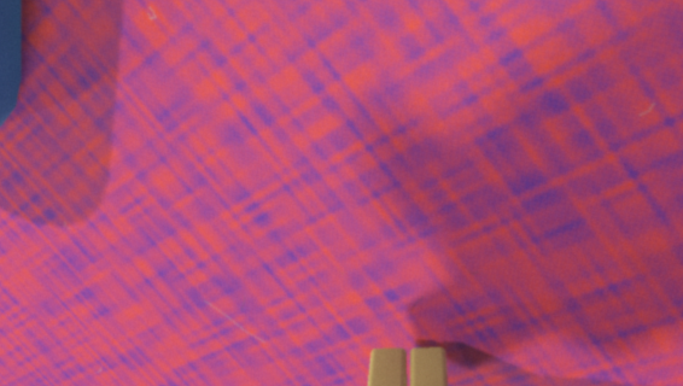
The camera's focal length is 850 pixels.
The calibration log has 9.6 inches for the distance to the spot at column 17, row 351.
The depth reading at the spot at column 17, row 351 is 9.6 inches.
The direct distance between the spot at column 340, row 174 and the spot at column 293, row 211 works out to 0.6 inches.
